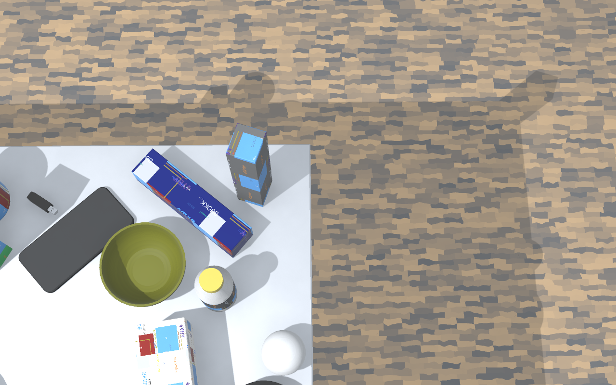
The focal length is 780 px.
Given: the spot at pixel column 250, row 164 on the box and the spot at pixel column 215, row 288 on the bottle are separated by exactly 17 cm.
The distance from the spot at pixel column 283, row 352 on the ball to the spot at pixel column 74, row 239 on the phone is 35 cm.
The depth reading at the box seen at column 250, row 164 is 98 cm.
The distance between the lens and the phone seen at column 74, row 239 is 113 cm.
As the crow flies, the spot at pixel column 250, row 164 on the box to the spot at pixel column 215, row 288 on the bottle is 17 cm.
